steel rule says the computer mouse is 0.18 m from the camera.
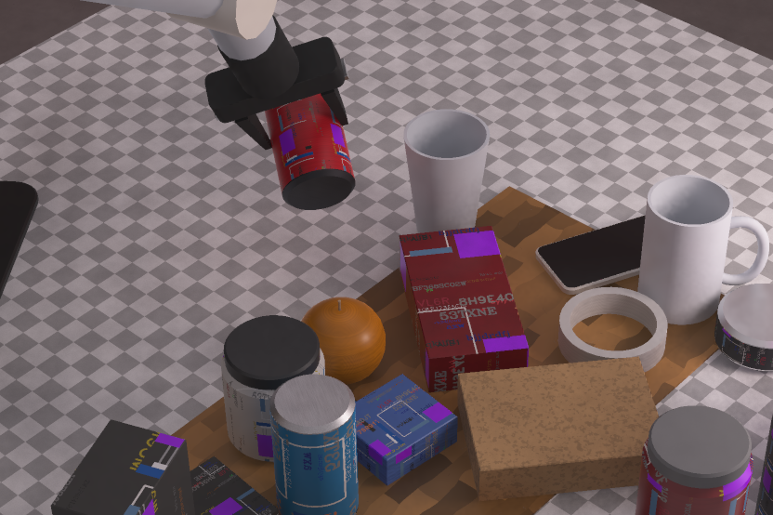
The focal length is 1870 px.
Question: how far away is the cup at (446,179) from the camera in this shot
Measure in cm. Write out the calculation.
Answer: Actual span ≈ 6.9 cm
Edge pixels: (409, 173), (484, 165)
Span in pixels = sqrt((484 - 409)^2 + (173 - 165)^2) = 75 px
Depth = focal length * actual span / span in pixels = 1870 * 6.9 / 75 = 172.0 cm
